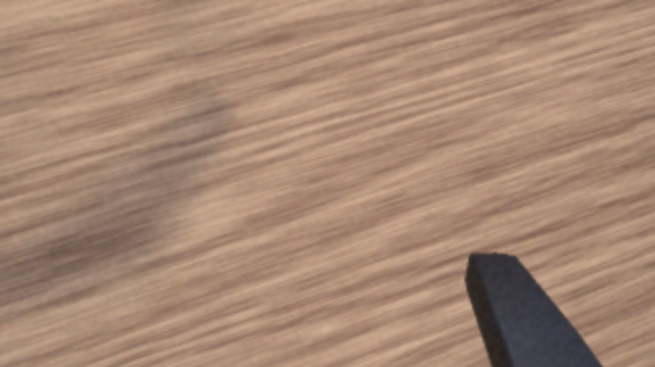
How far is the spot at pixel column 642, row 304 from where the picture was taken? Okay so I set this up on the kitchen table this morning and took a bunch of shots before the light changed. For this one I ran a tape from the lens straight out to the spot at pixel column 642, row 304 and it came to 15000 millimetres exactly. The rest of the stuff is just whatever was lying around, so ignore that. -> 15000 millimetres can't be right. It looks like about 256 millimetres.
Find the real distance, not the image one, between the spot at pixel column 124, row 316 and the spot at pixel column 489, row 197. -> 123 millimetres
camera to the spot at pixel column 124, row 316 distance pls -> 200 millimetres
